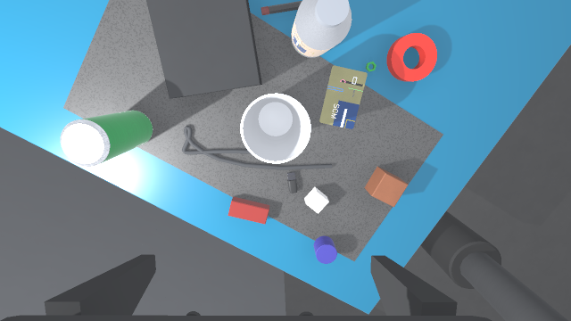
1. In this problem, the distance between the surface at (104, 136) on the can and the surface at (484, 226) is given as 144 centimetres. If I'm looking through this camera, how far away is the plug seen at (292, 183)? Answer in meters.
0.525
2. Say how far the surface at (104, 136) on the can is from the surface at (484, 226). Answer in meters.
1.44
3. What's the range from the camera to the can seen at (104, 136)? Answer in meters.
0.367
